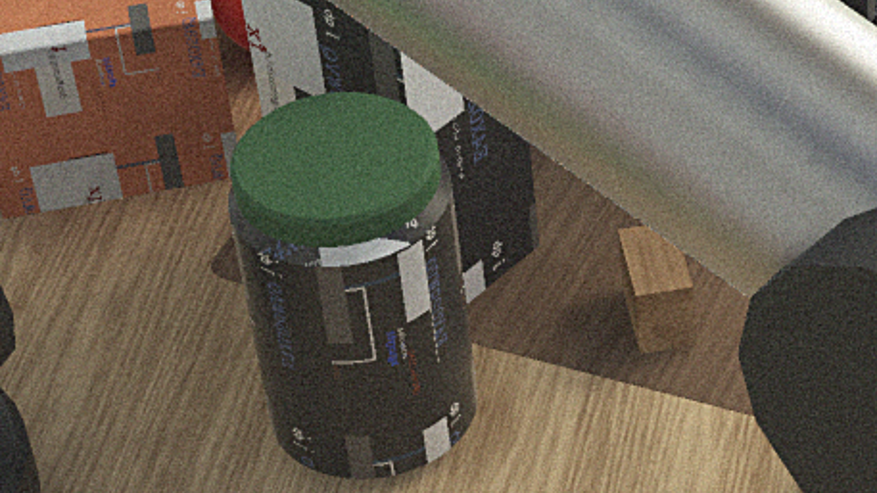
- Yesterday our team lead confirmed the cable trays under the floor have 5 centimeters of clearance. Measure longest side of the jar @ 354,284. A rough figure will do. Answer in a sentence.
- Along its longest axis, the jar @ 354,284 measures 16 centimeters.
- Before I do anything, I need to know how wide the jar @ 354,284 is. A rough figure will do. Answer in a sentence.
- The jar @ 354,284 measures 8 centimeters across.
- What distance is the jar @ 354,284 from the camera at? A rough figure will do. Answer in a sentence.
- Seen from the camera, the jar @ 354,284 lies at a depth of 110 centimeters.
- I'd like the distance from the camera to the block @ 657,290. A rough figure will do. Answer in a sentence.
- Relative to the camera, the block @ 657,290 sits at a depth of 121 centimeters.
